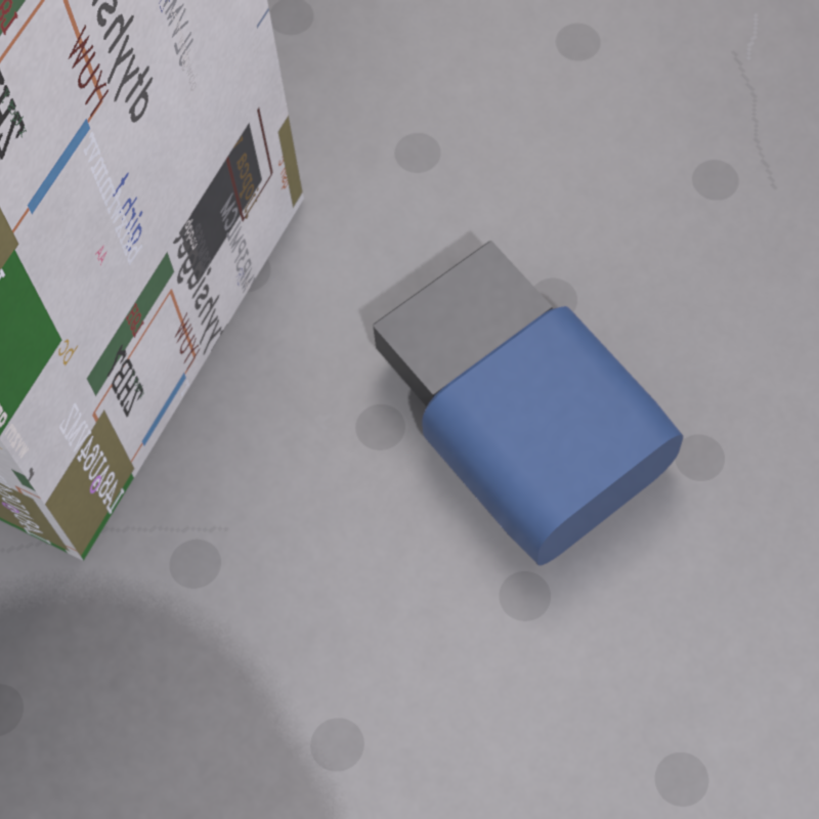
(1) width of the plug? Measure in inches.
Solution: 1.1 inches
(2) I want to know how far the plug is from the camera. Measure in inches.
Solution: 9.1 inches
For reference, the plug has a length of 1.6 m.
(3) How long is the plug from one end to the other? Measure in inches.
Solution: Roughly 1.6 inches. The 1.6 m figure must have the wrong number or unit.
